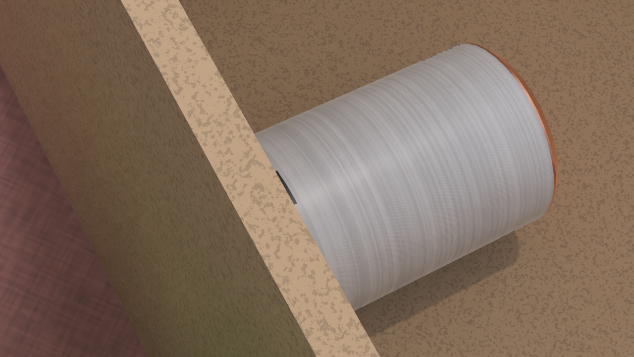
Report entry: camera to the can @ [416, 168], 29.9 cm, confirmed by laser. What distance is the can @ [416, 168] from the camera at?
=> 29.9 cm
